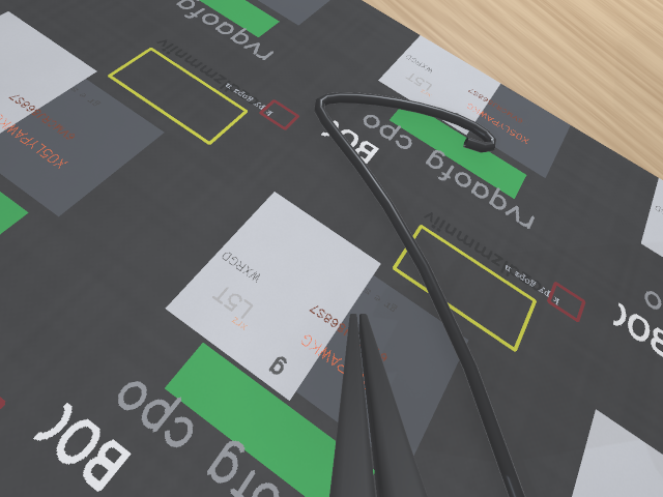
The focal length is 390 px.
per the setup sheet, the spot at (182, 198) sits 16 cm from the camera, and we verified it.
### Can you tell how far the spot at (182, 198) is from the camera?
16 cm

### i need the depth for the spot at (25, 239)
14.2 cm

